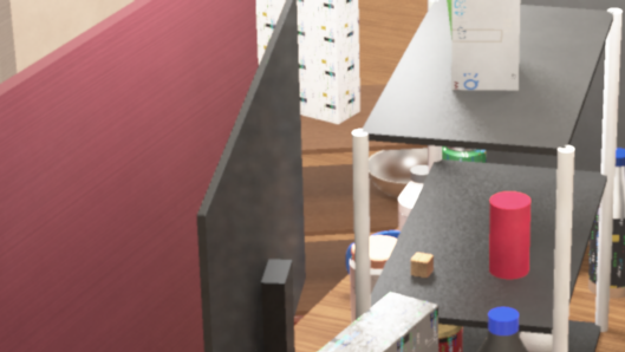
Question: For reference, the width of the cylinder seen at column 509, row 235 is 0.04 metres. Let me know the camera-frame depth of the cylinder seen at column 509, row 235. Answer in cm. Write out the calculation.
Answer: Physical span ~ 4.0 cm (given)
Edges: (489, 235), (528, 235)
Apparent span = 528 - 489 = 39 px
Focal length ~ 2240 px
Distance = focal length * physical span / apparent span = 2240 * 4.0 / 39 = 229.7 cm
